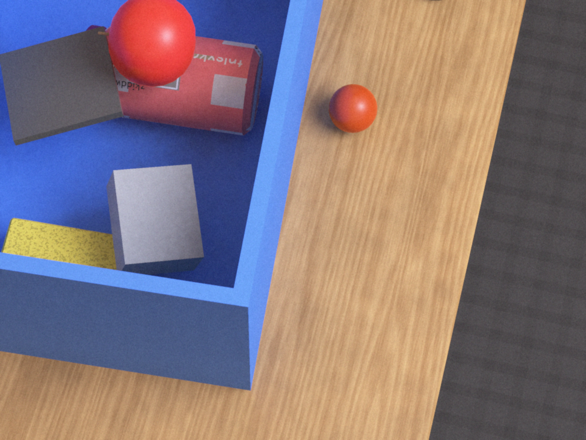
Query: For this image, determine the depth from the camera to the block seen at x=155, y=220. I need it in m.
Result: 1.36 meters
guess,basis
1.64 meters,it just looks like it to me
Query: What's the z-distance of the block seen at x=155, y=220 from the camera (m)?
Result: 1.36 meters
